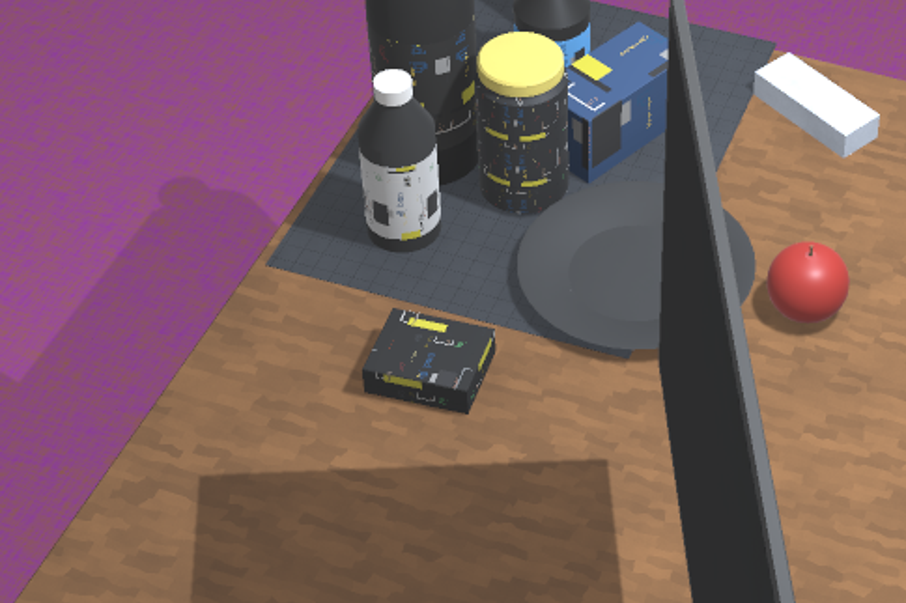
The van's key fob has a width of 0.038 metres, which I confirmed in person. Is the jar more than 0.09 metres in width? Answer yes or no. no
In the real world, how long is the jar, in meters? 0.15 metres
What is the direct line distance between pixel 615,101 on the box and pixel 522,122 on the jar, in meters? 0.11 metres
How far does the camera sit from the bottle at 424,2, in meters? 1.68 metres
